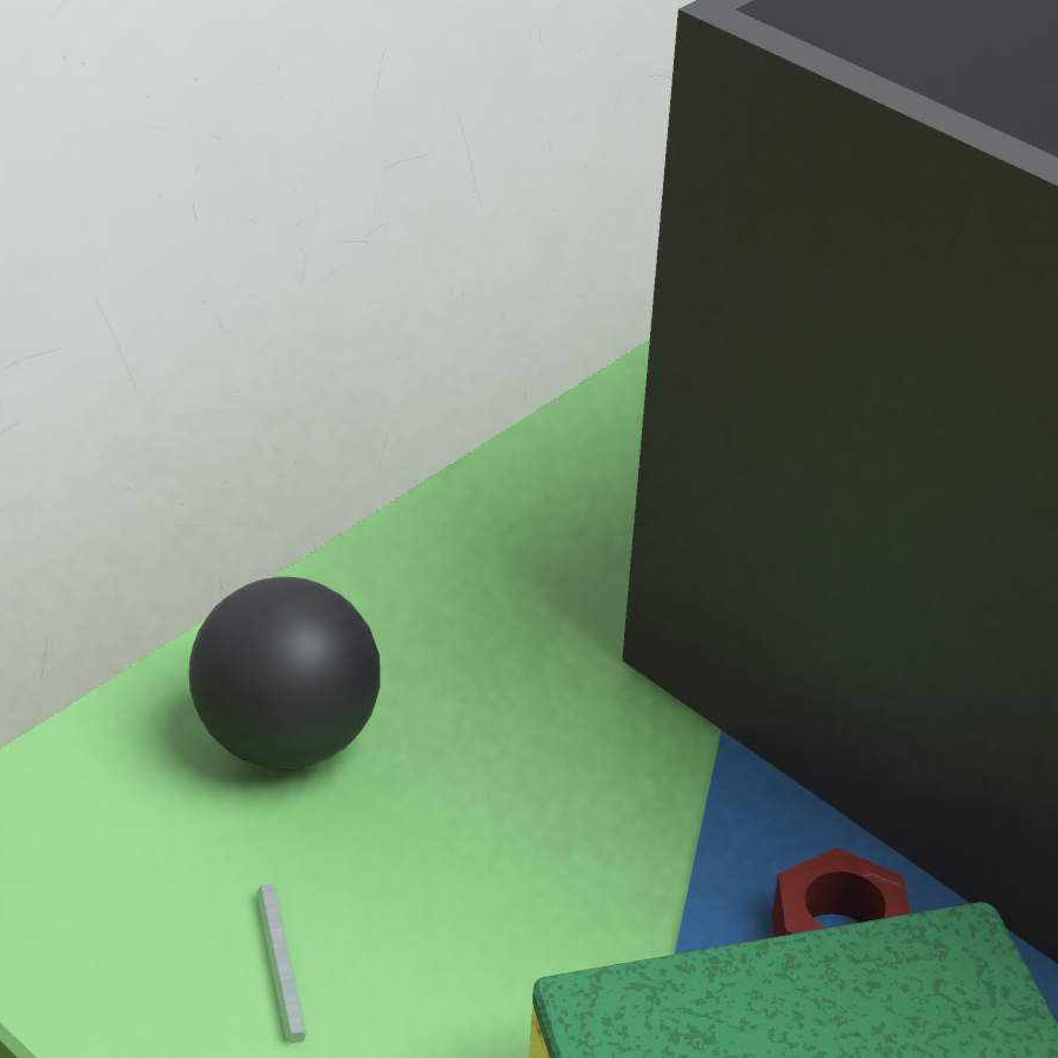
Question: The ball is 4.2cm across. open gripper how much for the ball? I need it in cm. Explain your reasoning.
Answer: Actual size = 4.2 cm (from the question)
No estimate is needed, so the answer is 4.2 cm.
